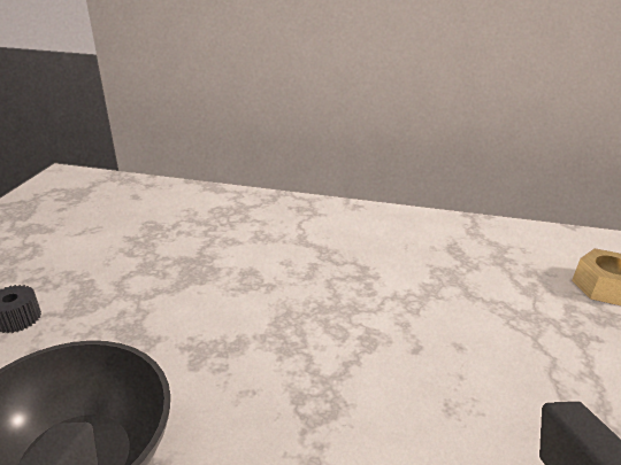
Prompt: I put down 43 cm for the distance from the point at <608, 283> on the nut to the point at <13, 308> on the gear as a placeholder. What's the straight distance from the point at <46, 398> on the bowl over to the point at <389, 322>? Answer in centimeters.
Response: Between the point at <46, 398> on the bowl and the point at <389, 322>, the distance is 20.5 cm.

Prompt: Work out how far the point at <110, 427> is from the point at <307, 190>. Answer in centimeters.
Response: As the crow flies, the point at <110, 427> to the point at <307, 190> is 42.4 cm.

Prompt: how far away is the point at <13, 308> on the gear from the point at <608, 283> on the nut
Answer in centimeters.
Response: The distance from the point at <608, 283> on the nut to the point at <13, 308> on the gear is 39.1 cm.

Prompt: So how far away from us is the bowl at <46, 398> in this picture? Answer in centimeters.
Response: The bowl at <46, 398> sits 26 cm from the camera.

